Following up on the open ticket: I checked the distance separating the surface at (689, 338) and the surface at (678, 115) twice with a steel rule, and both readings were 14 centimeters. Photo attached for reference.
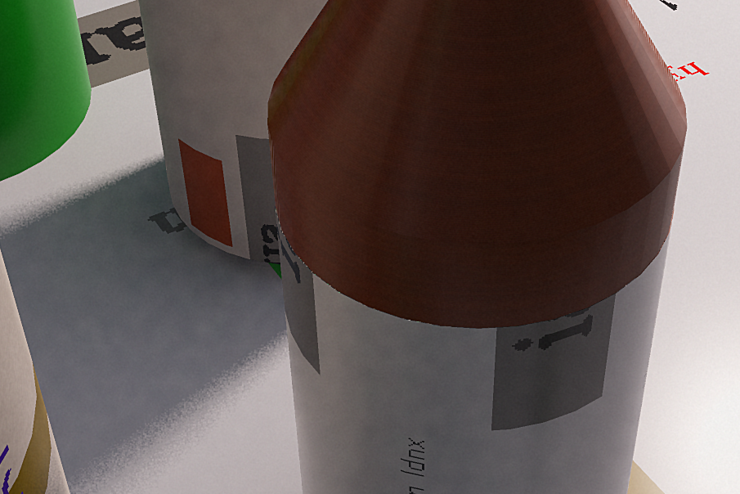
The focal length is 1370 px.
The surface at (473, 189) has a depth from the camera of 18.9 centimeters.
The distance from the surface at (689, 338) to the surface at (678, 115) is 14 centimeters.
